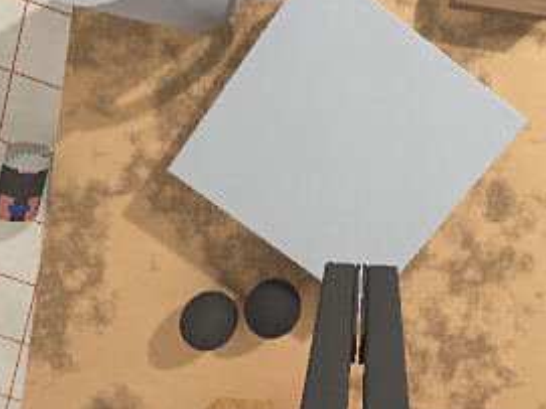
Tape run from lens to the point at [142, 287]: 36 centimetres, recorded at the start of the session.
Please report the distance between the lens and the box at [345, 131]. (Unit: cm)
about 24.3 centimetres

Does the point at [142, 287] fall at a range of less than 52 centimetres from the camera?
yep

